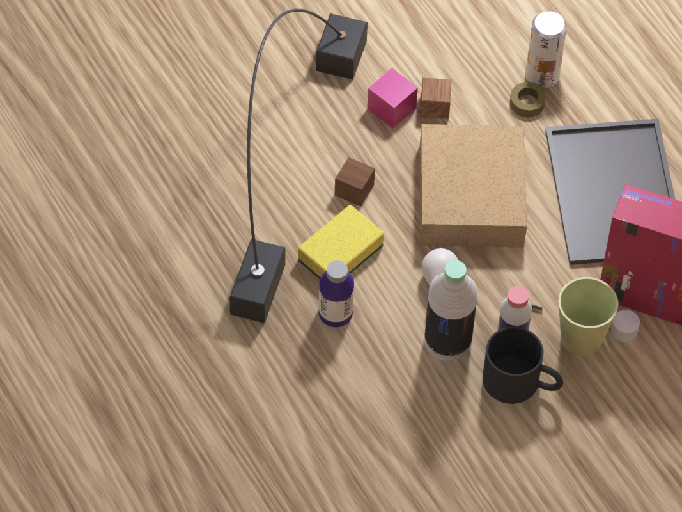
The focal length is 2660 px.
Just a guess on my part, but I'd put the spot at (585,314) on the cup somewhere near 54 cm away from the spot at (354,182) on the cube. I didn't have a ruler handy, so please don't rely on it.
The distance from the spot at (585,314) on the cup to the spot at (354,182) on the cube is 40 cm.
